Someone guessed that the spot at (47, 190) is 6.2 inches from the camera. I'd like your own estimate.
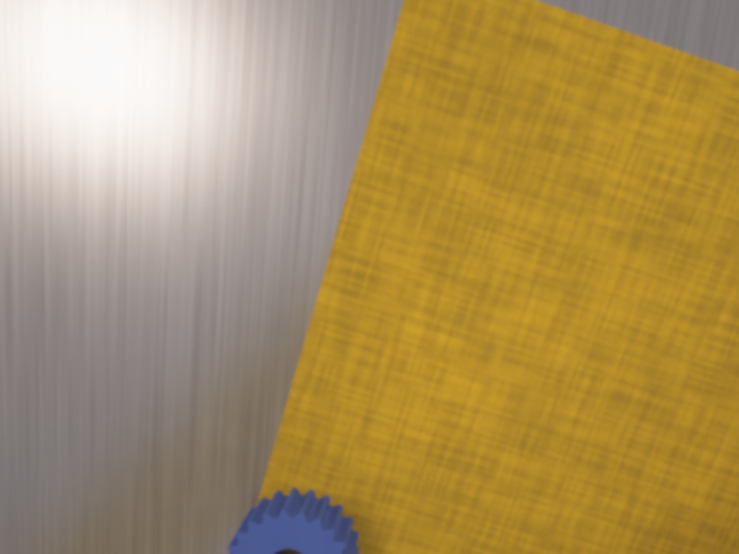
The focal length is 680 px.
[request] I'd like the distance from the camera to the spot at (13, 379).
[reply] 7 inches
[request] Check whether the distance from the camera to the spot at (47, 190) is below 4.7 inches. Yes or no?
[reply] No
